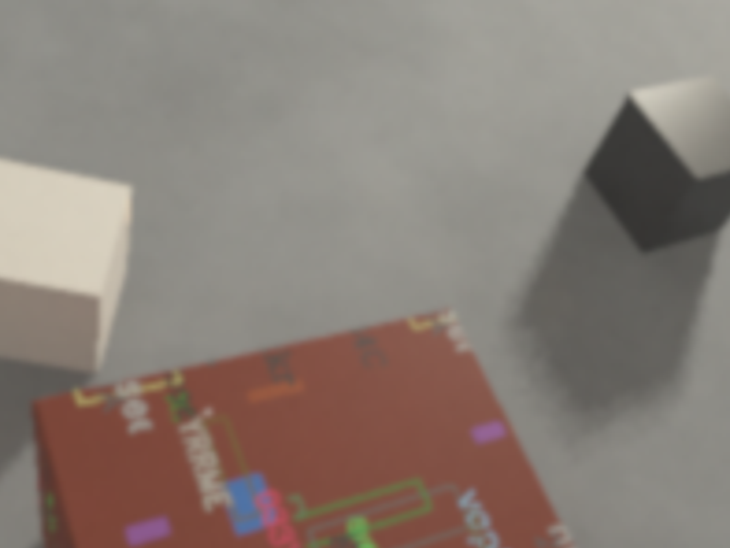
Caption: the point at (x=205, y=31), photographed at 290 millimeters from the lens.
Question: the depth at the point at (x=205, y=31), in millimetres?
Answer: 290

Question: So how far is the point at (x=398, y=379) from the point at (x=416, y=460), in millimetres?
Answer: 15

